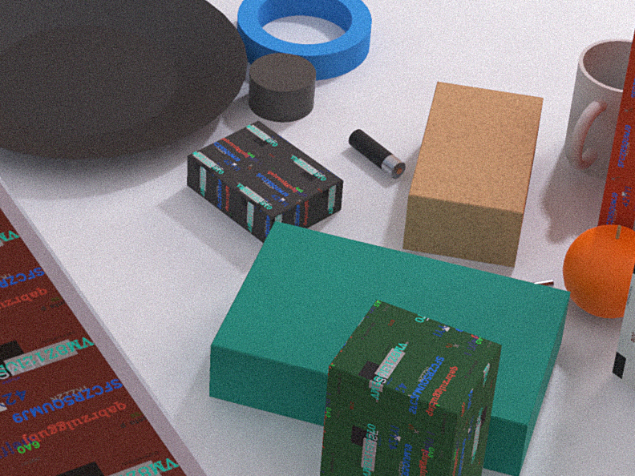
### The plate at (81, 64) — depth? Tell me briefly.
About 1.55 meters from the camera.

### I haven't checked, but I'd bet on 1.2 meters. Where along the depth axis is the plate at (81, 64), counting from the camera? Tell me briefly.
Looks like 1.55 meters.

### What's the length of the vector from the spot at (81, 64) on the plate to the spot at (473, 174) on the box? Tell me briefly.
Roughly 0.34 meters in a straight line.

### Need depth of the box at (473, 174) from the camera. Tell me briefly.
Roughly 1.39 meters from the viewpoint.

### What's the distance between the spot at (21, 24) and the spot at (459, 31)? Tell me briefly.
Close to 0.35 meters.

